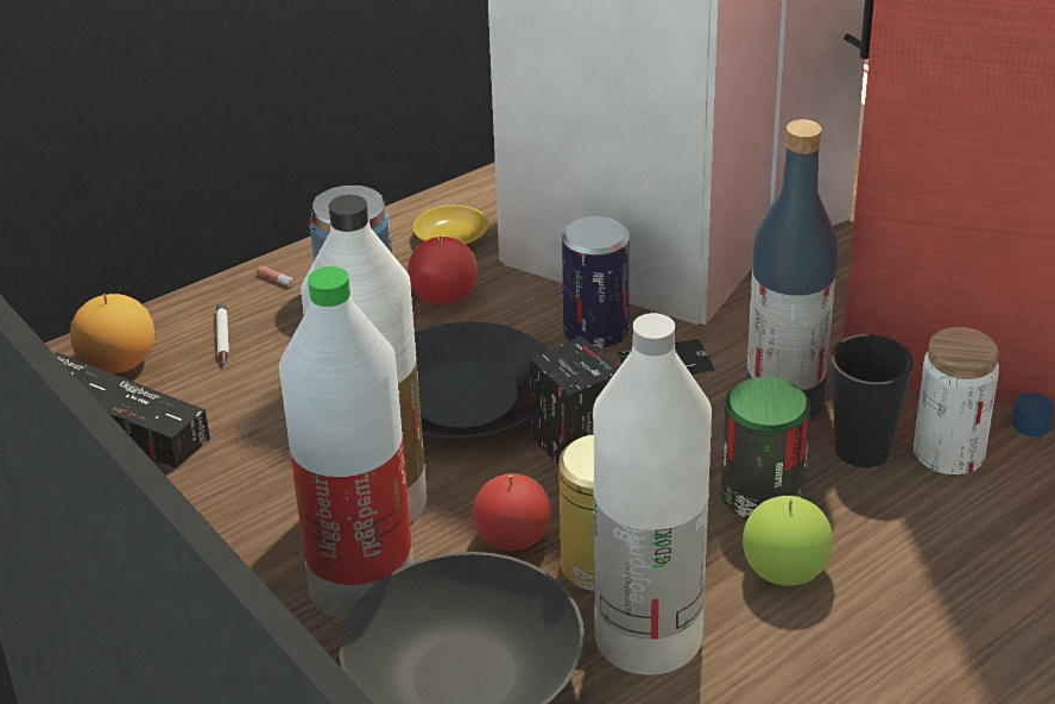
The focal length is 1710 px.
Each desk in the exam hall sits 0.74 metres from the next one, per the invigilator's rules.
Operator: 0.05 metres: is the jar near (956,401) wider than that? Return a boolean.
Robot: True
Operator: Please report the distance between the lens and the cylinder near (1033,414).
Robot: Roughly 1.6 metres
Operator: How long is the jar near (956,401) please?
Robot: Roughly 0.14 metres
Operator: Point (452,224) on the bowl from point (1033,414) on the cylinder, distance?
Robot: Roughly 0.67 metres
